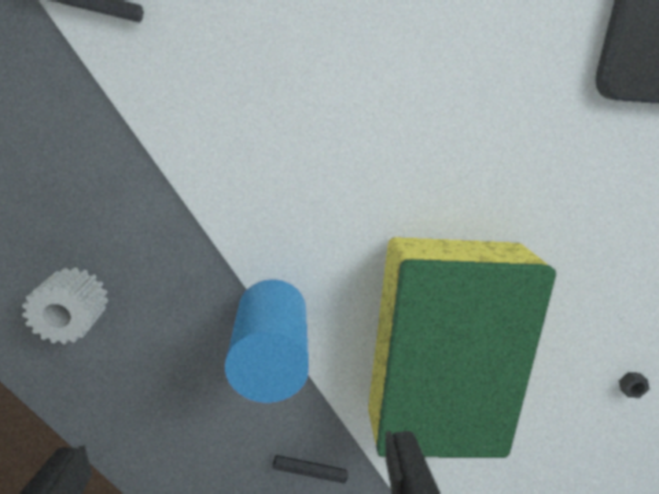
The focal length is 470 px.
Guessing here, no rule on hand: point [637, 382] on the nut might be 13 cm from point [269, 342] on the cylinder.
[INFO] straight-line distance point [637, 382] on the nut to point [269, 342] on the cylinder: 21 cm
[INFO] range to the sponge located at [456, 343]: 21 cm
